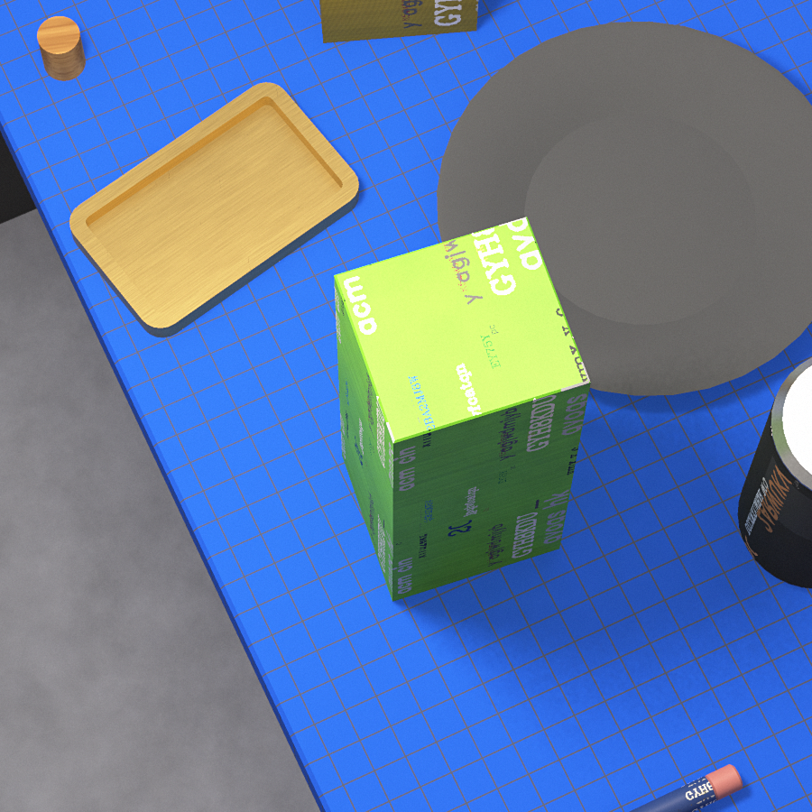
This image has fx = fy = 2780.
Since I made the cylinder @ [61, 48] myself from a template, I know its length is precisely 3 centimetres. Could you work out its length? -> 3 centimetres
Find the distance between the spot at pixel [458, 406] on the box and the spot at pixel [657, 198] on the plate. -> About 28 centimetres
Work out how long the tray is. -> About 12 centimetres
